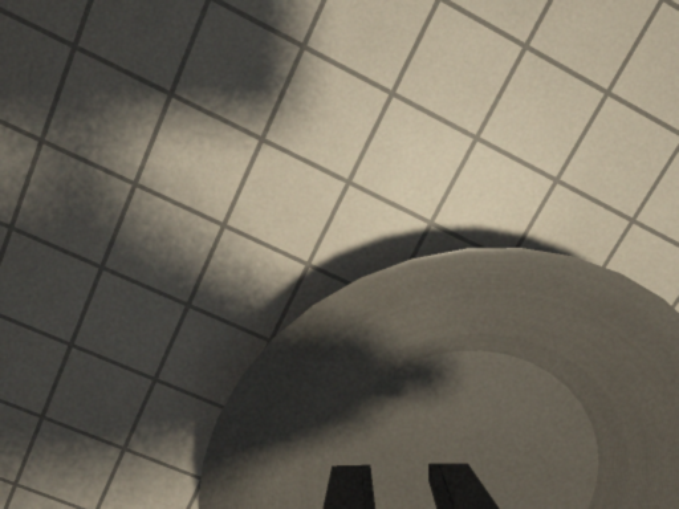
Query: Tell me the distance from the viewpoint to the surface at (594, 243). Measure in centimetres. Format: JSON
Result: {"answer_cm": 13.2}
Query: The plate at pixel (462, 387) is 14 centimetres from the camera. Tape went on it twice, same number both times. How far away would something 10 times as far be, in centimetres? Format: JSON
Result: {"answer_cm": 140}
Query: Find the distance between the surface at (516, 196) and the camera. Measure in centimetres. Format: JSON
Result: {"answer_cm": 13.2}
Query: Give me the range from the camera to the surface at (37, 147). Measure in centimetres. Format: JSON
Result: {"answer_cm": 12.5}
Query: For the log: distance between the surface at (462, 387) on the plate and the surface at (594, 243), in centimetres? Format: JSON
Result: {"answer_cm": 5.6}
